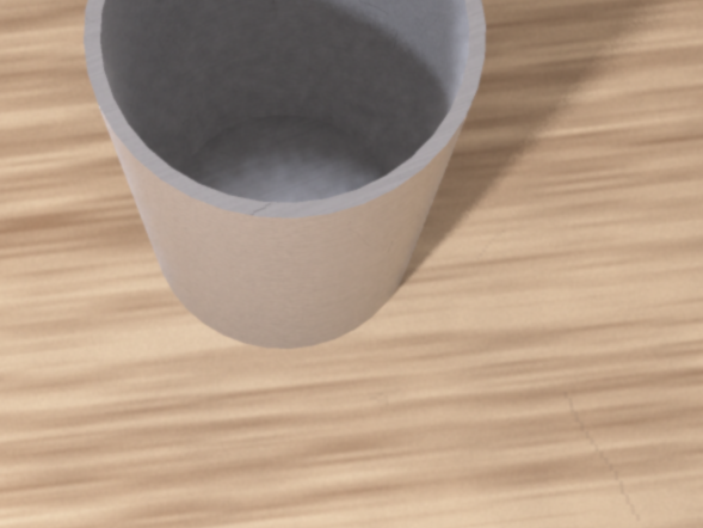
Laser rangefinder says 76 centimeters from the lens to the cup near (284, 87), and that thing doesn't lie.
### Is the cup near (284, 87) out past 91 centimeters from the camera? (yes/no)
no

